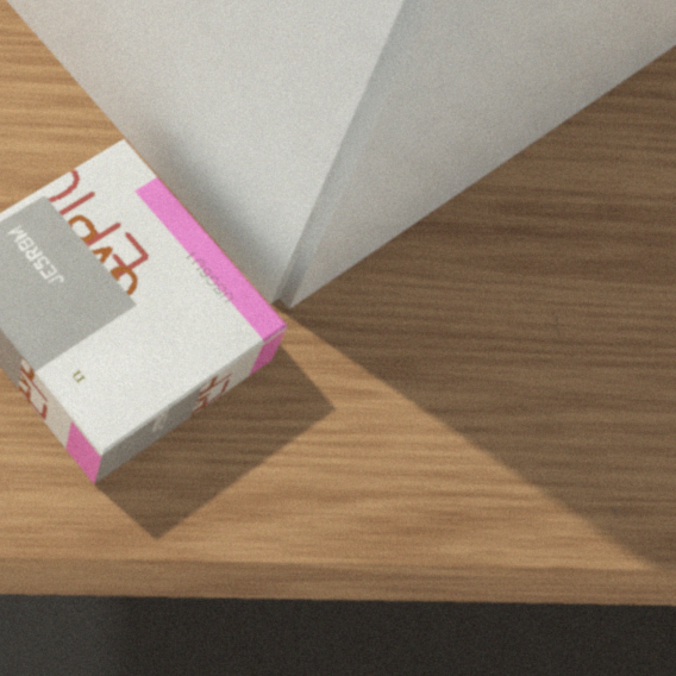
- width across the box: 2.7 inches.
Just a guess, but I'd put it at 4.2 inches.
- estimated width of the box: 2.7 inches.
